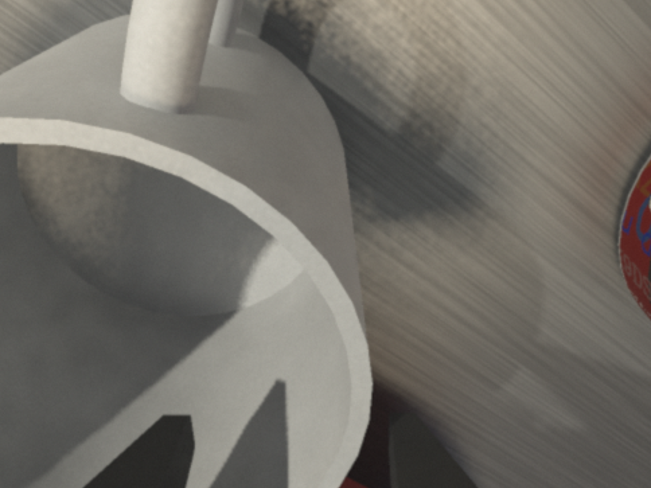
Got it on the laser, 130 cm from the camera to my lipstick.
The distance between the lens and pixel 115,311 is 16.9 cm.
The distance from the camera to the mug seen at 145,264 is 16.8 cm.
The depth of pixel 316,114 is 13.2 cm.
